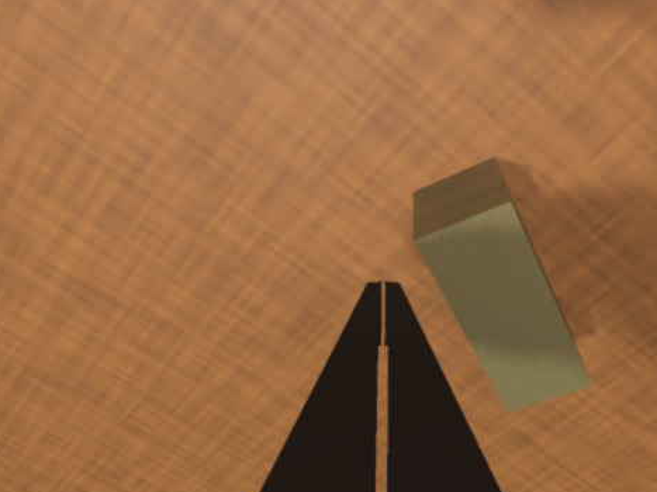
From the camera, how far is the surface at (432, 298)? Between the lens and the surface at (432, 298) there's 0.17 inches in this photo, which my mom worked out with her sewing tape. Roughly 9.1 inches. The 0.17 inches figure must have the wrong number or unit.
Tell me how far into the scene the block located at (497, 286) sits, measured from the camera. Roughly 7.1 inches.
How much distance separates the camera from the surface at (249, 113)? Roughly 7.9 inches.
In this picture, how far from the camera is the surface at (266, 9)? Roughly 7.1 inches.
